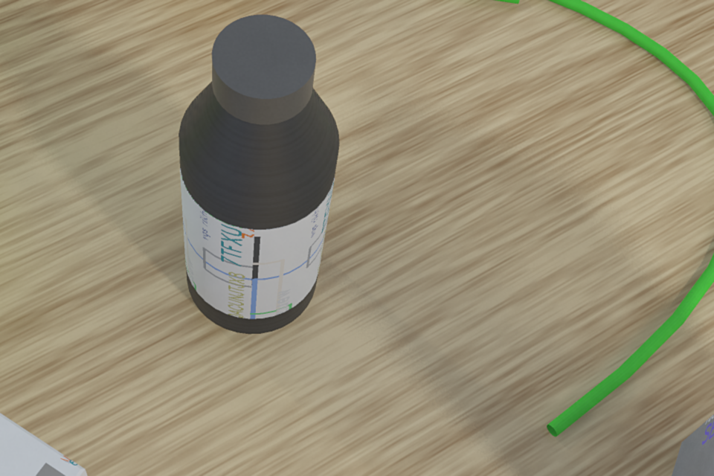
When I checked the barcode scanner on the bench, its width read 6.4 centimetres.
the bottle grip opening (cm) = 4.9
